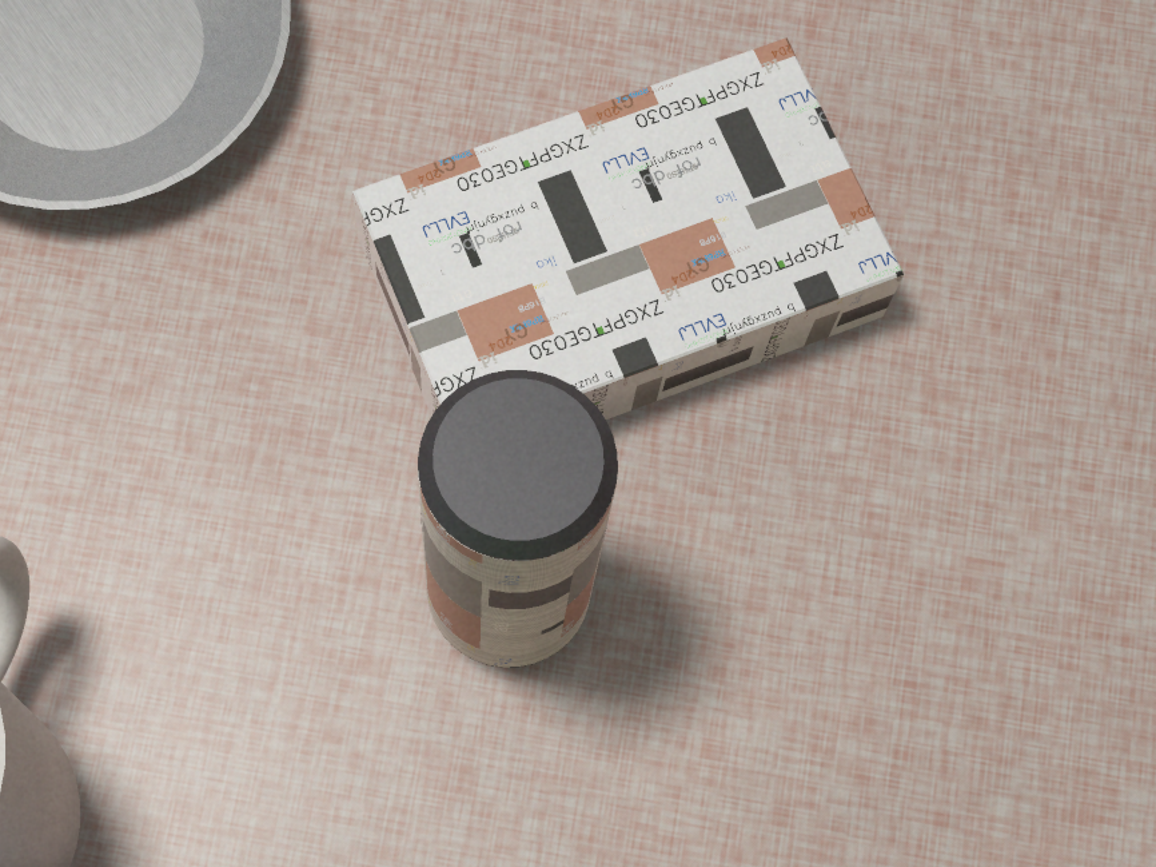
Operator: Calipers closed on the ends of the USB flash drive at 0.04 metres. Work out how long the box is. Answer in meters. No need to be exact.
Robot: 0.16 metres.
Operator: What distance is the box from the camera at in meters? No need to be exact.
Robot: 0.65 metres.
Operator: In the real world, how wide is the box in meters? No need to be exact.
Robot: 0.1 metres.
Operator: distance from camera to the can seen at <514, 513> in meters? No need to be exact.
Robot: 0.52 metres.
